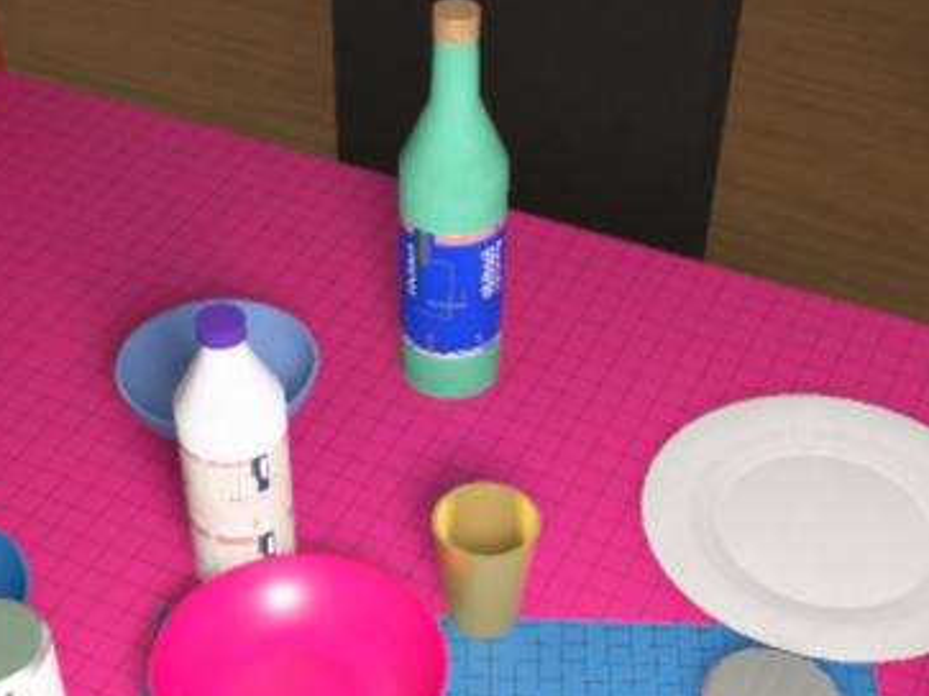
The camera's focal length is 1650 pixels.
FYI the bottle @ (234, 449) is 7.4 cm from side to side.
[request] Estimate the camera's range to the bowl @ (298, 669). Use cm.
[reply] Roughly 120.6 cm
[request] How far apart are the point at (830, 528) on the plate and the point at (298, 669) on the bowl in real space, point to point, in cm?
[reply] Roughly 43.6 cm
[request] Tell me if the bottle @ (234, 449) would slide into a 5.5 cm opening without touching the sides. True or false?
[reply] False
